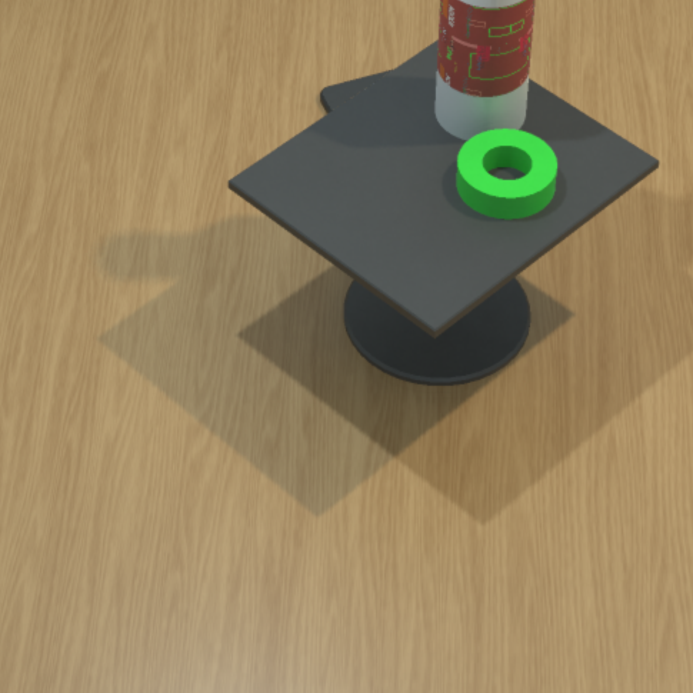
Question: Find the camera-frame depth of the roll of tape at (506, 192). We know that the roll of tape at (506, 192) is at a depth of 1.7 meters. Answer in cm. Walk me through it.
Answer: Depth = 170.0 cm (as stated)
No estimate is needed, so the answer is 170.0 cm.
